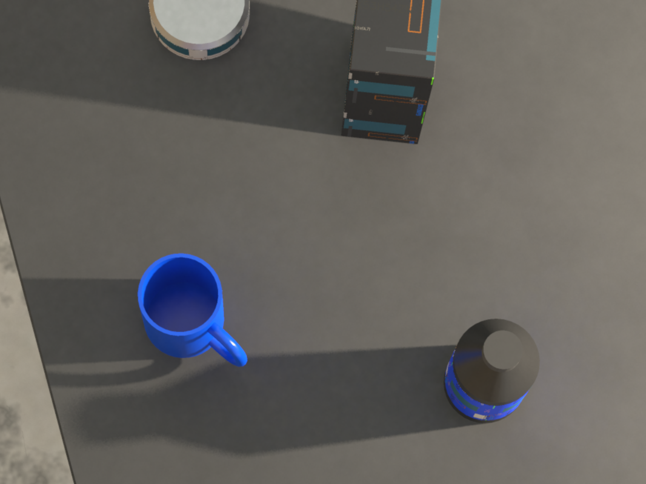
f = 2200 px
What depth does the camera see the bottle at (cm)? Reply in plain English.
Around 168 cm.

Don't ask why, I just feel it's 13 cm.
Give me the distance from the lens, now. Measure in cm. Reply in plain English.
Looks like 168 cm.

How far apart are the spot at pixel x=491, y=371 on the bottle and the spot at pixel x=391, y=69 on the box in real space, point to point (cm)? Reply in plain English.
I'd say 24 cm.

